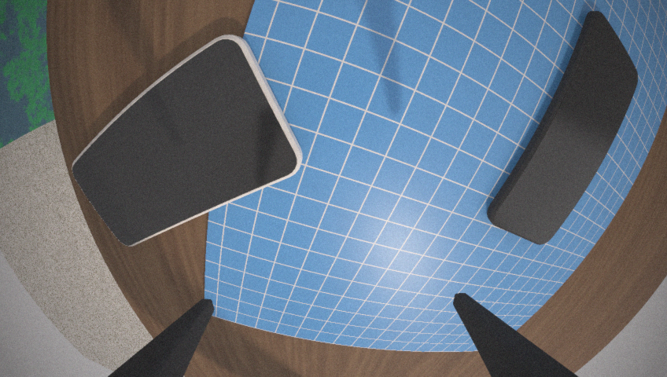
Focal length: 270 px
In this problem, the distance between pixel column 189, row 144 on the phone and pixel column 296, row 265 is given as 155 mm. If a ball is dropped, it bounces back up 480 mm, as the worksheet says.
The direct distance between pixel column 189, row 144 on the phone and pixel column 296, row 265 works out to 155 mm.
